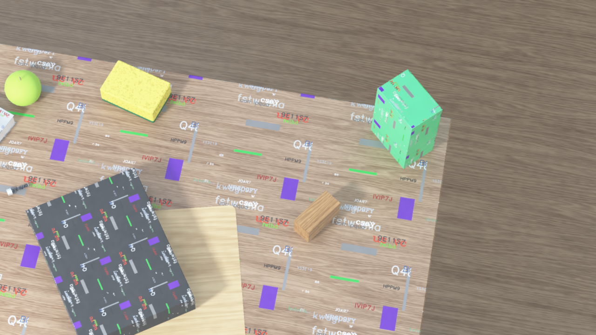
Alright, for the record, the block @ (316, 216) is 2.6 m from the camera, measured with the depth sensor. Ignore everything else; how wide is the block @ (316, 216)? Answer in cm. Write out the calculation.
Depth = 260.0 cm, as given
Opposite edges: (307, 207), (325, 225)
Span in the image = √((325 - 307)² + (225 - 207)²) = 25 px
Focal length ≈ 1490 px
Actual span = depth × span in the image / focal length = 260.0 × 25 / 1490 = 4.4 cm
